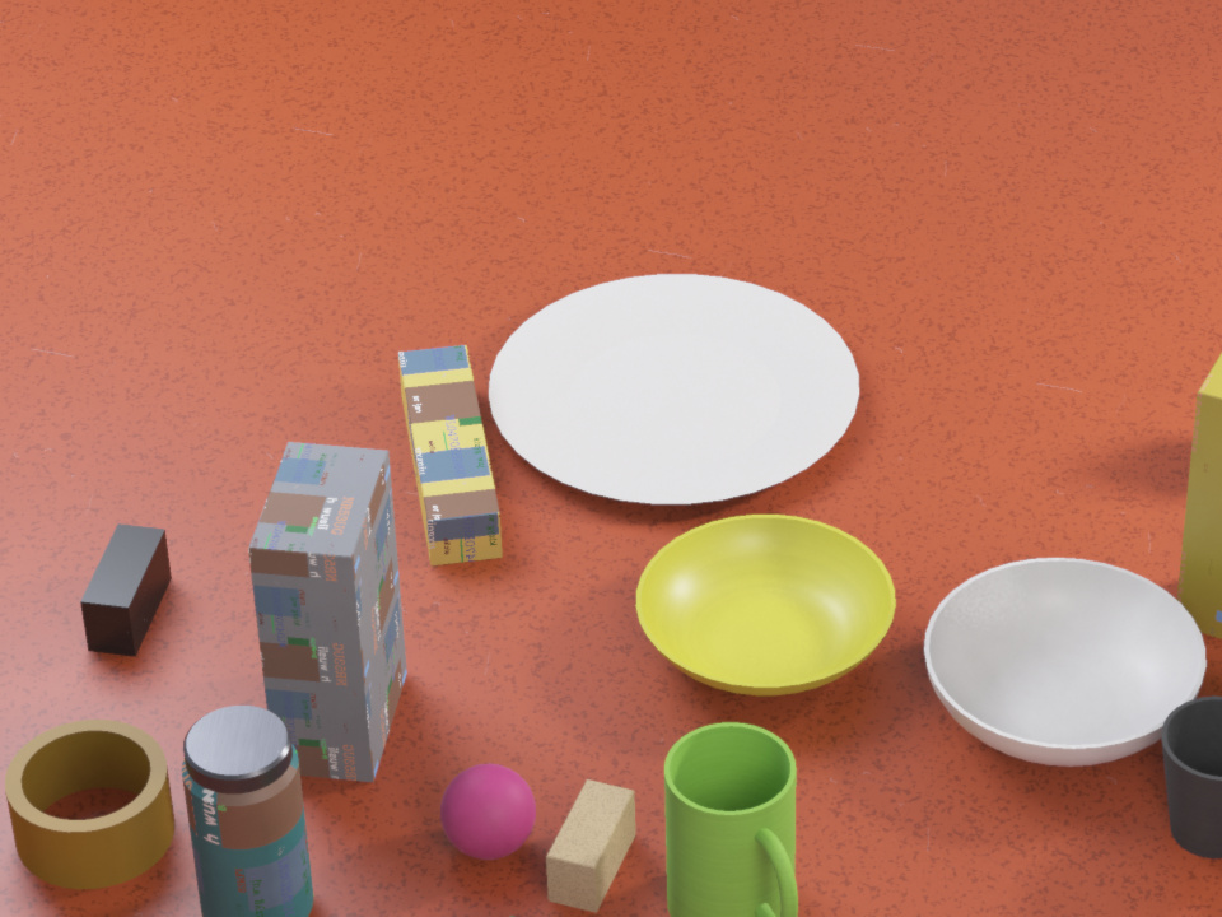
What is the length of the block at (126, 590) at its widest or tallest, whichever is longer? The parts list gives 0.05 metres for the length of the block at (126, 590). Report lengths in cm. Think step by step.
Actual size ≈ 5.0 cm (as stated)
There's nothing to calculate: the length is 5.0 cm.
